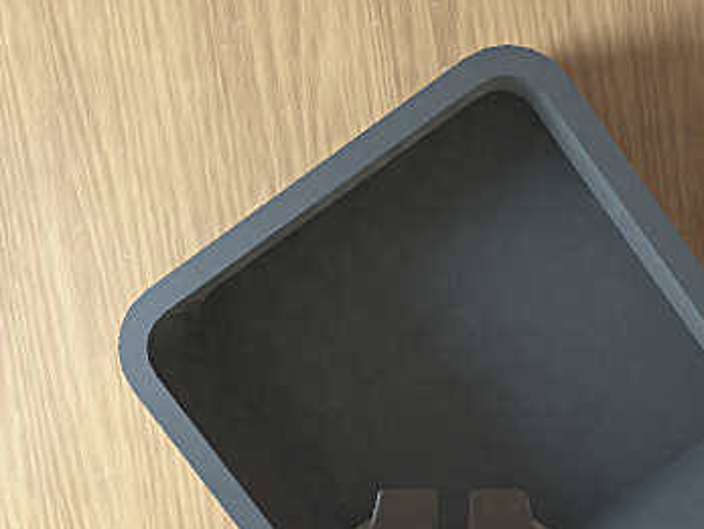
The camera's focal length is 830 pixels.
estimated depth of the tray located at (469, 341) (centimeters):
27
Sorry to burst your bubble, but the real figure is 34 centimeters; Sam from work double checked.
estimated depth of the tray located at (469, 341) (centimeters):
34
